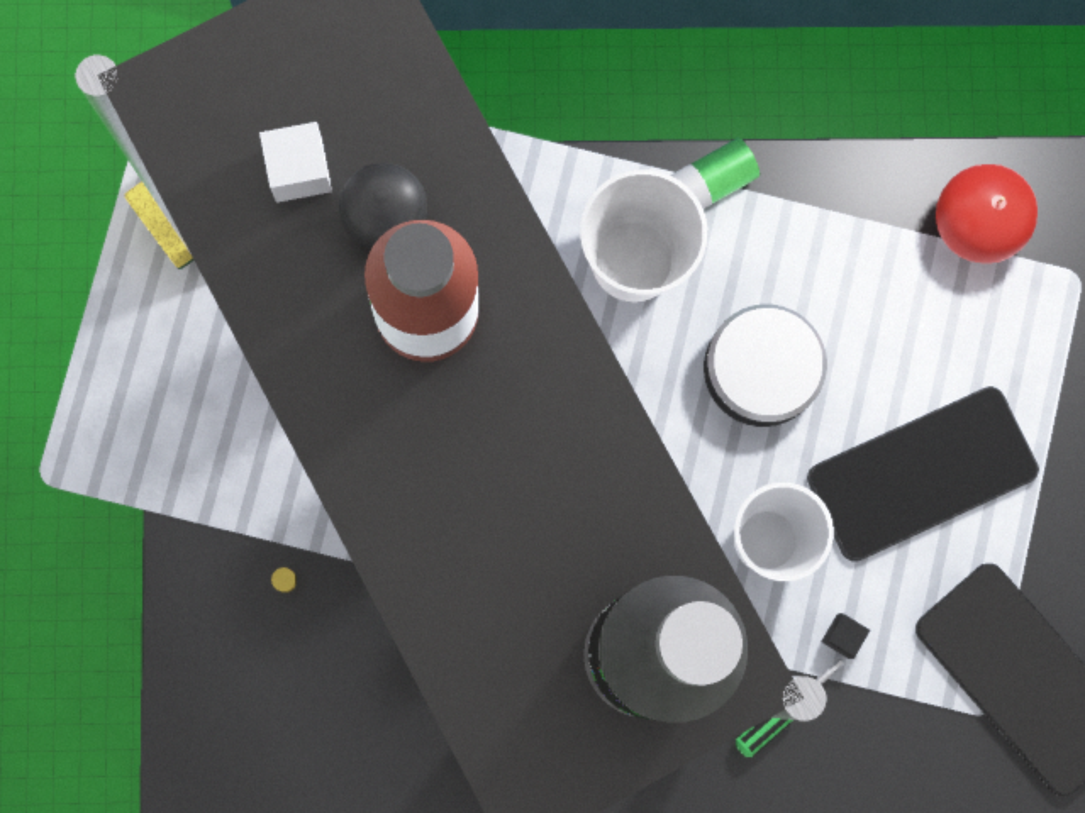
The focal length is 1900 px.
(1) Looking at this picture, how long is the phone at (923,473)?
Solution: 0.15 meters
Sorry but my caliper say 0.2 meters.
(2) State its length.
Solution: 0.2 meters
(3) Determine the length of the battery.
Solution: 0.07 meters
